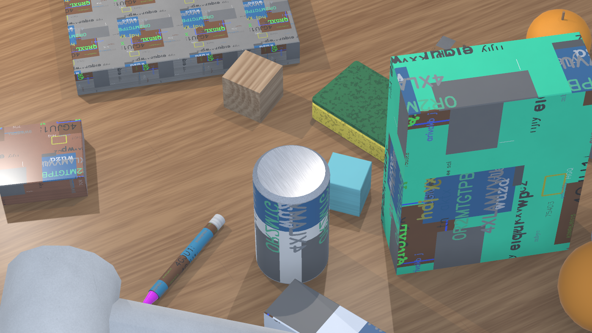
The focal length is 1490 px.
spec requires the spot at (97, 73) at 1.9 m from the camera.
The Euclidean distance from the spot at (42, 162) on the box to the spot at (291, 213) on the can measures 0.28 m.
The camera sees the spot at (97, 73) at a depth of 1.47 m.
